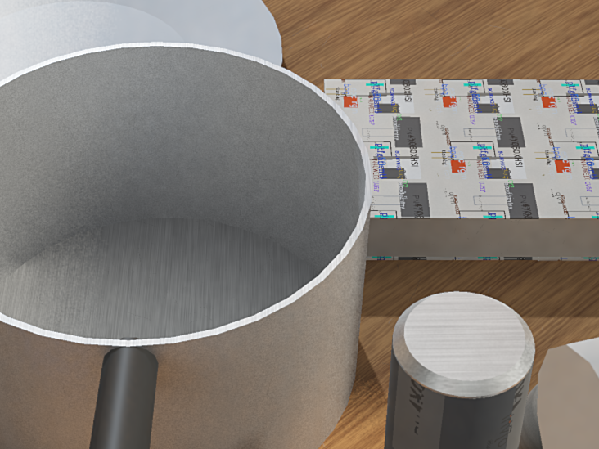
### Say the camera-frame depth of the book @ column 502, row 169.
771 mm.

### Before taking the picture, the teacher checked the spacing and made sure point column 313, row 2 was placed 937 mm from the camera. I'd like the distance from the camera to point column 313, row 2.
937 mm.

